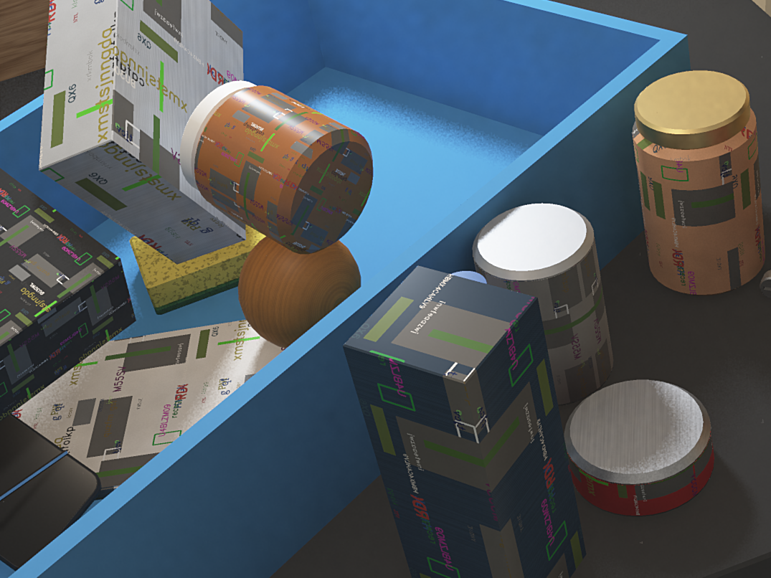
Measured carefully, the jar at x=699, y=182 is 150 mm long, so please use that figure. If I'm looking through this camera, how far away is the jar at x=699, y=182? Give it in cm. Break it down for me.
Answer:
Physical size = 15.0 cm (given)
Edges: (690, 71), (705, 294)
Size in pixels = √((705 − 690)² + (294 − 71)²) = 224 px
Focal length ≈ 1520 px
Depth = focal length × physical size ÷ size in pixels = 1520 × 15.0 ÷ 224 = 101.8 cm
